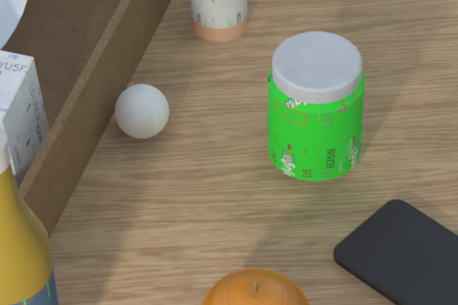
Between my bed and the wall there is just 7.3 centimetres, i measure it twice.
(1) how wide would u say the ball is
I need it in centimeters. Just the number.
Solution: 4.1
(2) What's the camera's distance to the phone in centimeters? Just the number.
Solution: 107.5
